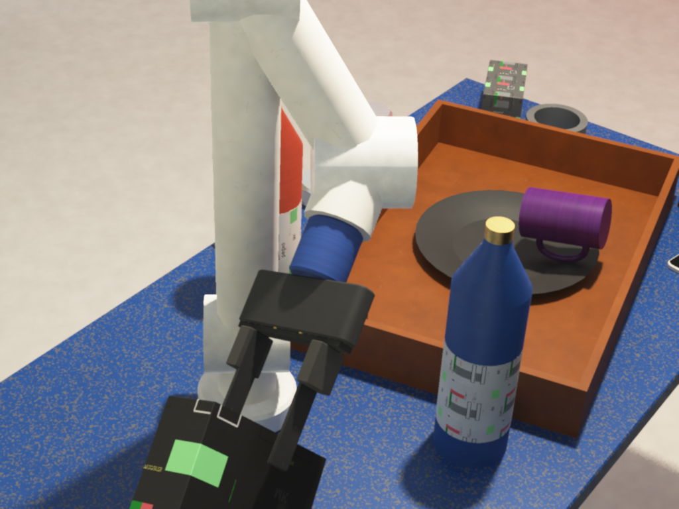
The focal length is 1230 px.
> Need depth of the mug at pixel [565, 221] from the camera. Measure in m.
1.68 metres
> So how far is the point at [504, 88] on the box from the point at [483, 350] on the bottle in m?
0.83 metres
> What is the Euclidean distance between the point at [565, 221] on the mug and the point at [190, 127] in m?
2.18 metres
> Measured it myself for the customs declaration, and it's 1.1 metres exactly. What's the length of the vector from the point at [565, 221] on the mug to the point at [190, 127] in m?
1.1 metres
